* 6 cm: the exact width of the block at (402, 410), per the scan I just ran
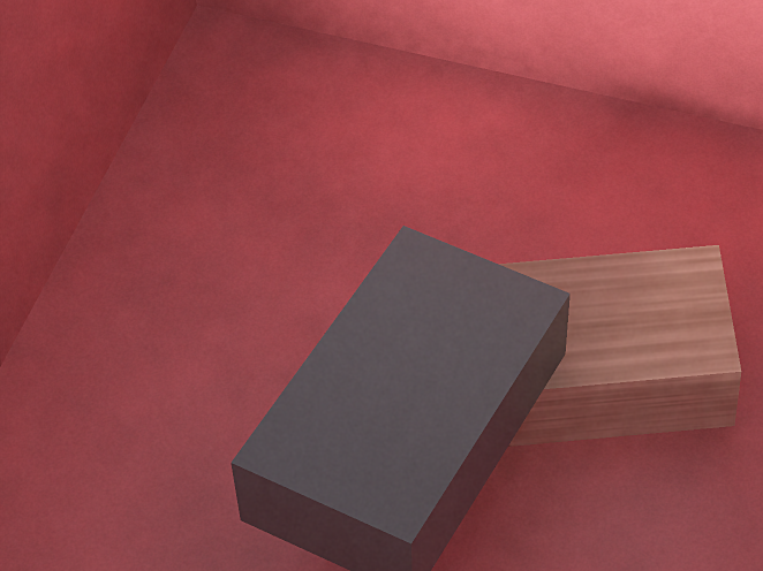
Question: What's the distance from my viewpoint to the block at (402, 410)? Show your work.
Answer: True size ≈ 6.0 cm (as stated)
Edges: (313, 350), (496, 463)
Apparent size = √((496 - 313)² + (463 - 350)²) = 215 px
Focal length ≈ 1910 px
Distance = focal length × true size / apparent size = 1910 × 6.0 / 215 = 53.3 cm
